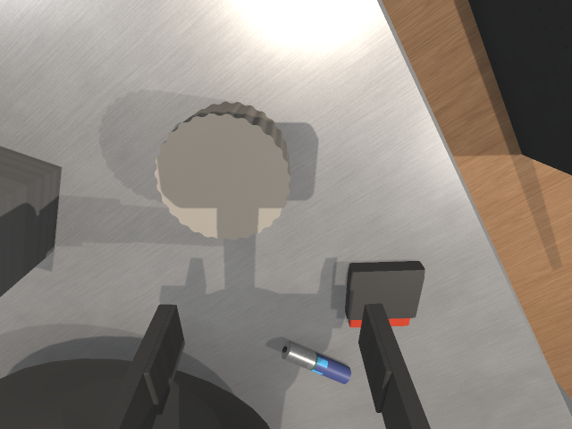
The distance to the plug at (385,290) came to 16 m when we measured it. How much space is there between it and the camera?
16 m can't be right. It looks like about 15.8 cm.

